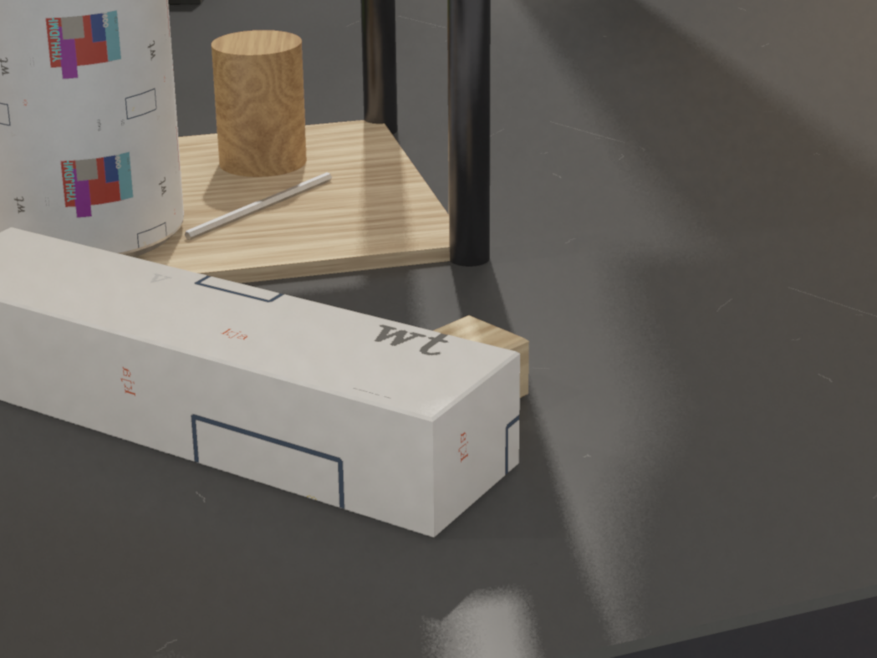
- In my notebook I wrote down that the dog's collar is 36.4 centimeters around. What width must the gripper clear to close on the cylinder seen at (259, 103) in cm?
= 3.6
